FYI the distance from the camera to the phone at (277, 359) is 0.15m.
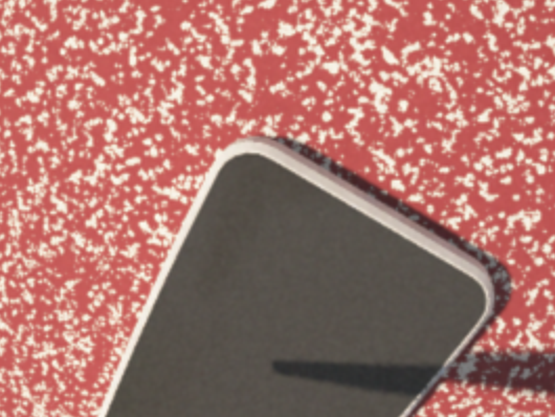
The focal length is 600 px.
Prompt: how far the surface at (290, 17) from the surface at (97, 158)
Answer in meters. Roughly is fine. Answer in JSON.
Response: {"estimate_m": 0.06}

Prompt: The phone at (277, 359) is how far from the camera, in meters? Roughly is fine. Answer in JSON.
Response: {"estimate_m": 0.15}

